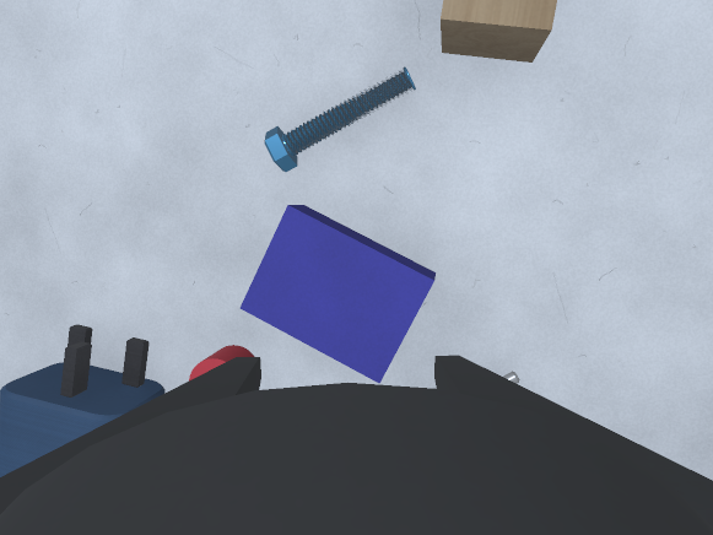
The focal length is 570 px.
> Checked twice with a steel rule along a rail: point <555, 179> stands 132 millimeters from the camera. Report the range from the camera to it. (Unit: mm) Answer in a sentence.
That's given as 132 millimeters.
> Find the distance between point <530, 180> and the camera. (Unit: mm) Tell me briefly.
133 millimeters.
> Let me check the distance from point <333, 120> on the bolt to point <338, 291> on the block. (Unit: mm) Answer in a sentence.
It comes to 39 millimeters.
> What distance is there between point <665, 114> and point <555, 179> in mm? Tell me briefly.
Straight line: 27 millimeters.
